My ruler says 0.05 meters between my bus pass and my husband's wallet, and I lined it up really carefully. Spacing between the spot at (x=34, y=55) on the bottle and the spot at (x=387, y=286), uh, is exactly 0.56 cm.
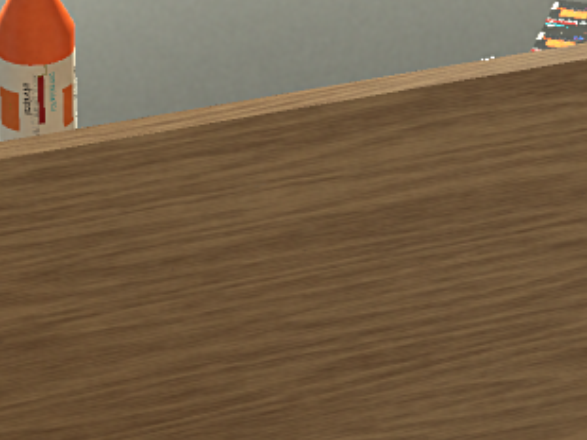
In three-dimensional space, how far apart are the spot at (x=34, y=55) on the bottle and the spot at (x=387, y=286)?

That 0.56 cm doesn't fit this picture. I'd estimate 0.56 meters.

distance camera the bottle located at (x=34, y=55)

2.69 meters.

